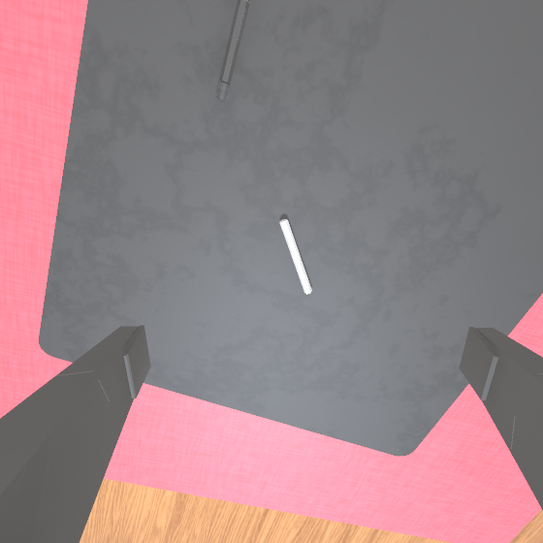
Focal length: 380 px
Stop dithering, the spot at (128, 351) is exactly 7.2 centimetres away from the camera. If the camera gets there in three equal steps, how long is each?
2.4 centimetres
